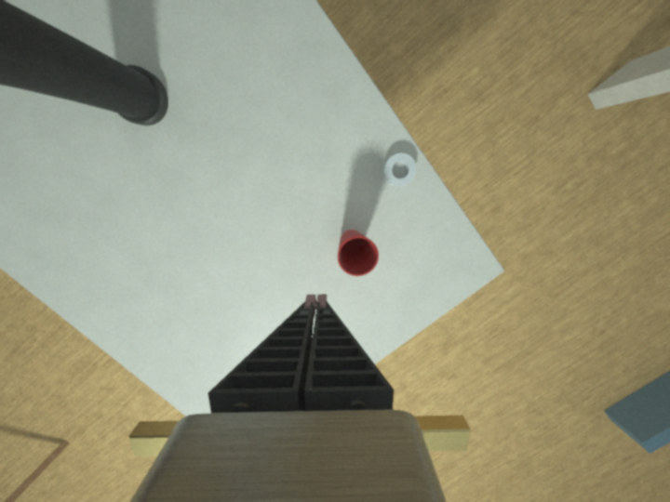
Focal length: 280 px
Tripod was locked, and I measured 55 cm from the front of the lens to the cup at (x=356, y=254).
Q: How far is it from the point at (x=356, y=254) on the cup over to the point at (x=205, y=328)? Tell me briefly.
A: 36.7 cm
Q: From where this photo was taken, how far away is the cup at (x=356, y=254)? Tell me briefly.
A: That's given as 55 cm.
